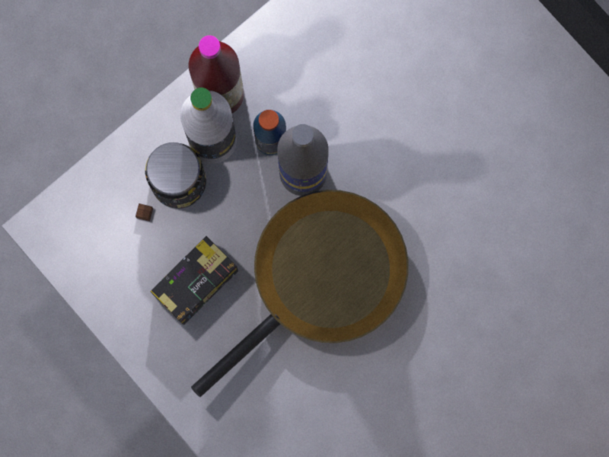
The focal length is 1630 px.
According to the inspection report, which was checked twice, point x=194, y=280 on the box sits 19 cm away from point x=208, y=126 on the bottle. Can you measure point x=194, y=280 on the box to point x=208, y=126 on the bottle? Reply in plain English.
The segment joining point x=194, y=280 on the box and point x=208, y=126 on the bottle has a length of 19 cm.
